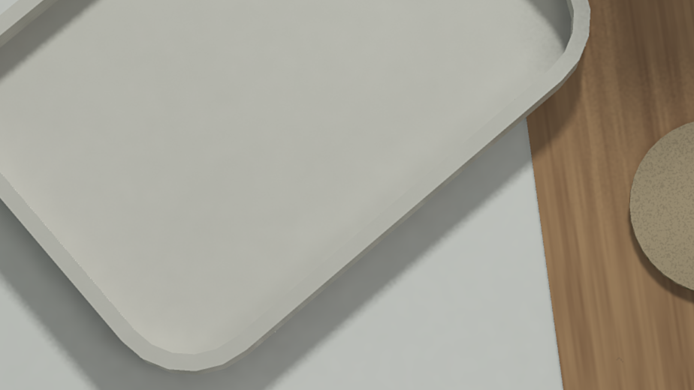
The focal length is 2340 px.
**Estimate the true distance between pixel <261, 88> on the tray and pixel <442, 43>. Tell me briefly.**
My estimate is 9.2 centimeters.

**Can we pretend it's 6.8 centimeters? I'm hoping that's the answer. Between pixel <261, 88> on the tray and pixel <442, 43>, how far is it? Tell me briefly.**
Roughly 9.2 centimeters in a straight line.

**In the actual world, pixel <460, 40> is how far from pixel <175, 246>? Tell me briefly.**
About 17.2 centimeters, straight-line.

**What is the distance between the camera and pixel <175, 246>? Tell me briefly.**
The camera is 113.6 centimeters from pixel <175, 246>.

